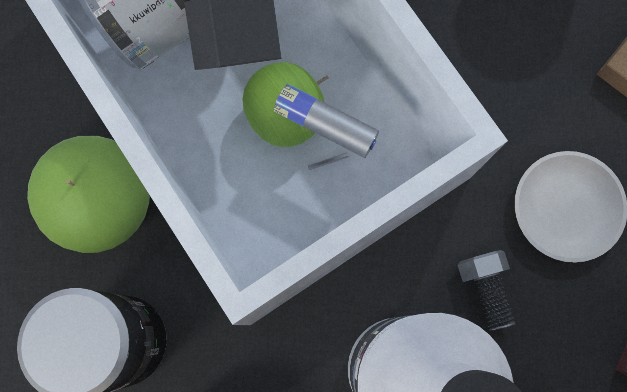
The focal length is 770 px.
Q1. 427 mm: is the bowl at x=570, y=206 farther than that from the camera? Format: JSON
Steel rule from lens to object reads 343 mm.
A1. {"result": false}

